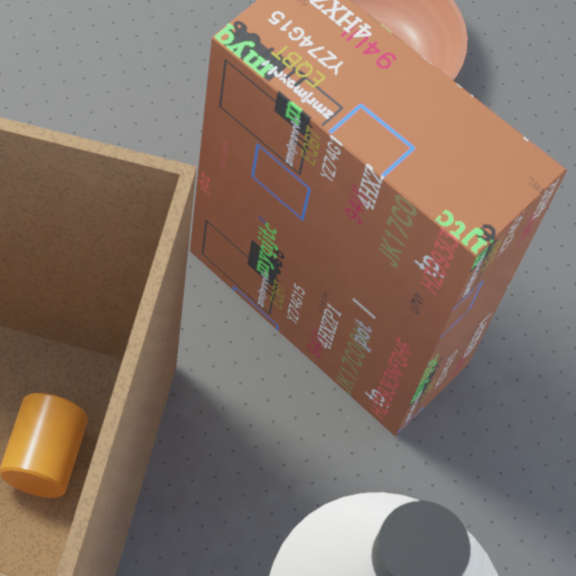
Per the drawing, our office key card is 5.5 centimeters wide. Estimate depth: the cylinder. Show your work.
Physical size ~ 3.5 cm
Opposite edges: (11, 434), (76, 455)
Apparent size = sqrt((76 - 11)**2 + (455 - 434)**2) = 68 px
Focal length ~ 1590 px
Distance = focal length * physical size / apparent size = 1590 * 3.5 / 68 = 81.8 cm
